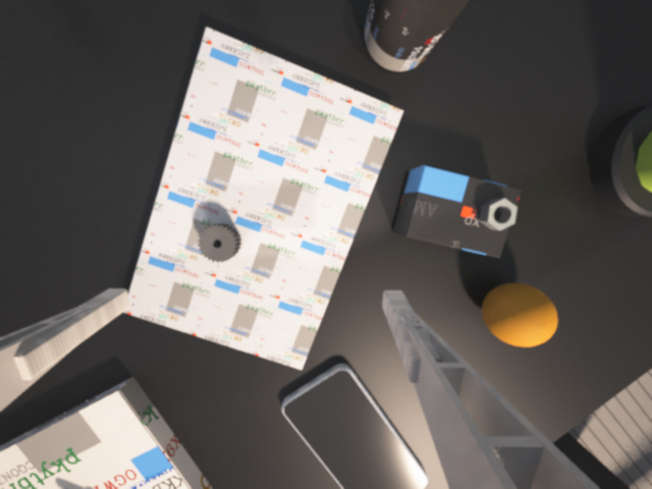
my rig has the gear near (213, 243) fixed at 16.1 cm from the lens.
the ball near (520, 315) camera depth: 15.8 cm
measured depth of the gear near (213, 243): 16.1 cm
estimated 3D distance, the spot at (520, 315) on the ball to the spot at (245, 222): 17.3 cm
